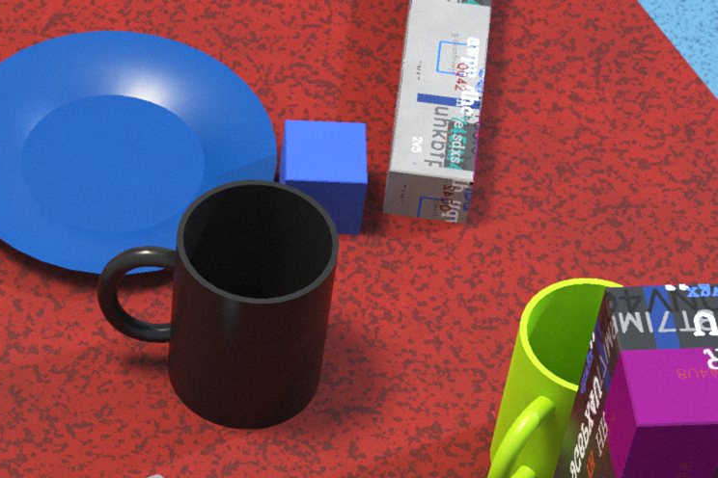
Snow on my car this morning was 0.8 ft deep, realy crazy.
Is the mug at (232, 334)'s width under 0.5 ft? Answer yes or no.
Yes.

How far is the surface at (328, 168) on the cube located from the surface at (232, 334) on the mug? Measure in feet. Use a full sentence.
From the surface at (328, 168) on the cube to the surface at (232, 334) on the mug it is 0.5 ft.

